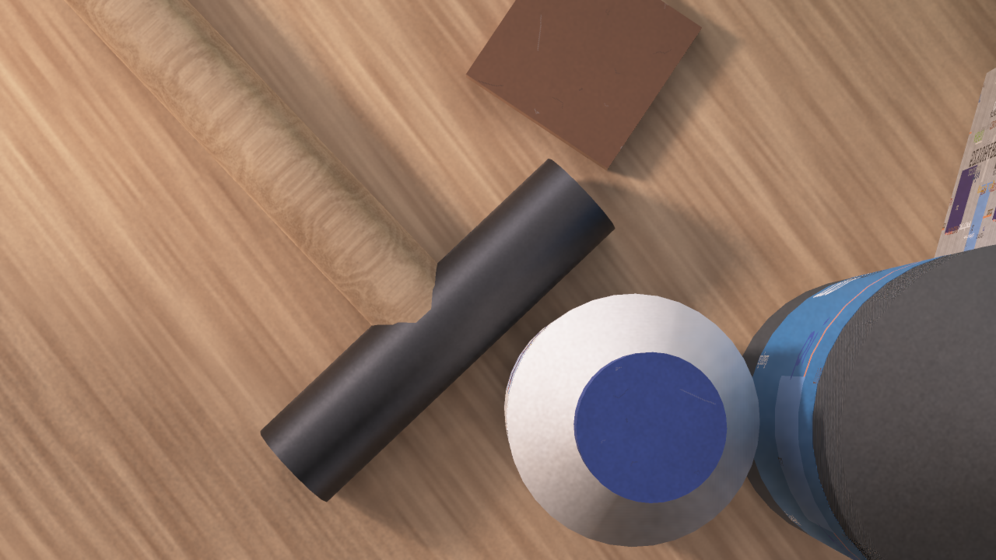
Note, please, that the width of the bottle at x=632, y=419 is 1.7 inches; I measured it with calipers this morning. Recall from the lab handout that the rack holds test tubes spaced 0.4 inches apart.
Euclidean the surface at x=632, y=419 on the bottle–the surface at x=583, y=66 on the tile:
5.8 inches
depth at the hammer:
17 inches
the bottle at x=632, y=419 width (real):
1.7 inches
